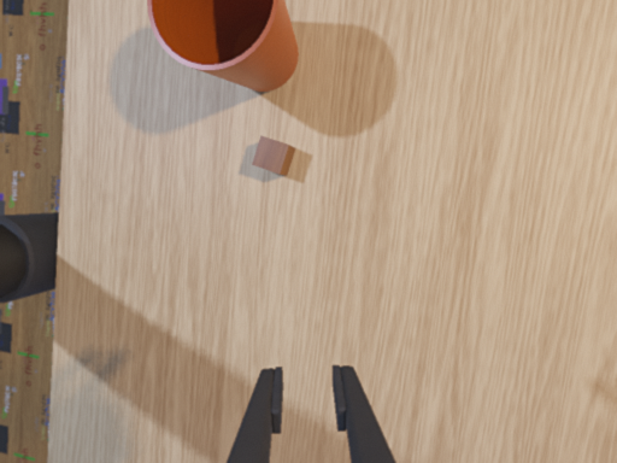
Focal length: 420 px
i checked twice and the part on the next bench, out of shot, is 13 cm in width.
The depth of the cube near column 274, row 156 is 35.4 cm.
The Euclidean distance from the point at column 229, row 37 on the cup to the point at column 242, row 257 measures 19.4 cm.
